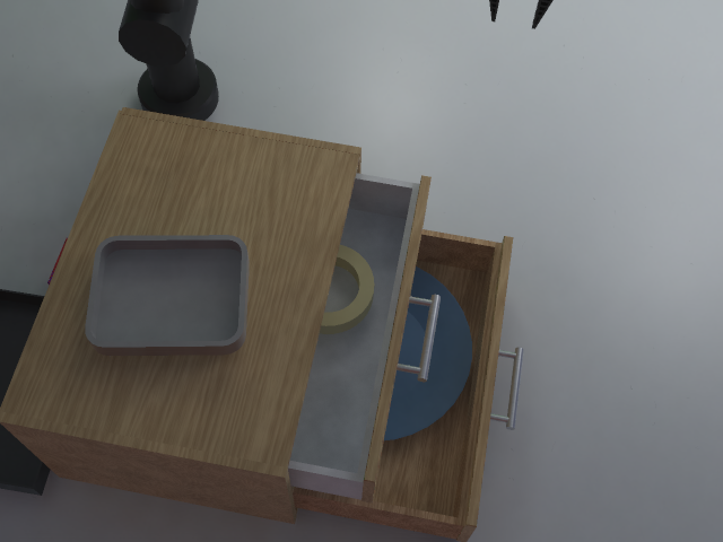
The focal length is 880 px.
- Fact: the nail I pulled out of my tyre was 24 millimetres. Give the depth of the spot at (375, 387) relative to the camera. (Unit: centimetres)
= 94.6
